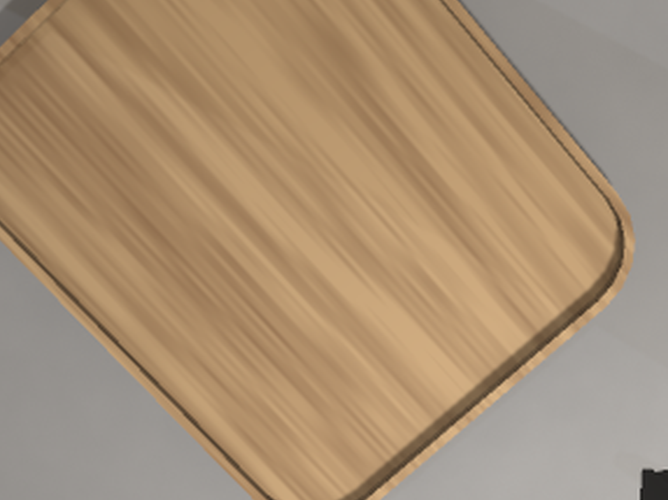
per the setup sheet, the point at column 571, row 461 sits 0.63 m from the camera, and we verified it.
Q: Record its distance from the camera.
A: 0.63 m.
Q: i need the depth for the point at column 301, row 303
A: 0.606 m.
